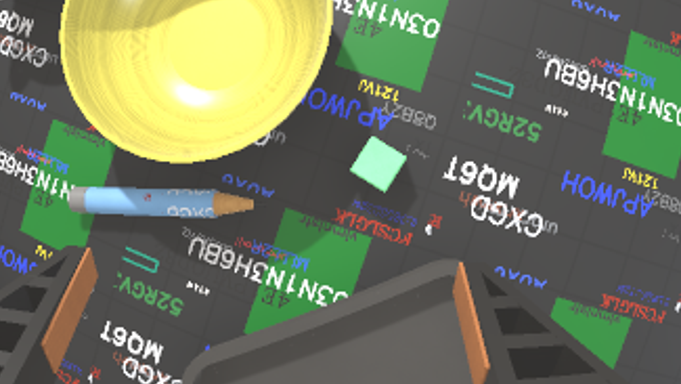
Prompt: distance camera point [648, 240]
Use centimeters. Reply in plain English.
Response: The camera is 34.4 centimeters from point [648, 240].

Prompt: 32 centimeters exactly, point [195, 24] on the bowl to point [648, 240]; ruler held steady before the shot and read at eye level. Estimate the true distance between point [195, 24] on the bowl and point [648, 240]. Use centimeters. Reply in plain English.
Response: From what you told me, 32 centimeters.

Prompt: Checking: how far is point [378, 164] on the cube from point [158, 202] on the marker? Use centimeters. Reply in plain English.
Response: I get 13.4 centimeters.

